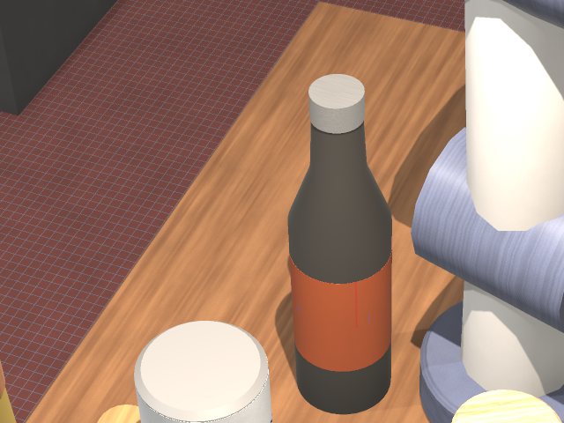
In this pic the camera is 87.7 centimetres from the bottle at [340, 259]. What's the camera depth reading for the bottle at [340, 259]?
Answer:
87.7 centimetres.
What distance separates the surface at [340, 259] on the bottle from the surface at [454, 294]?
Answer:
Approx. 18.4 centimetres.
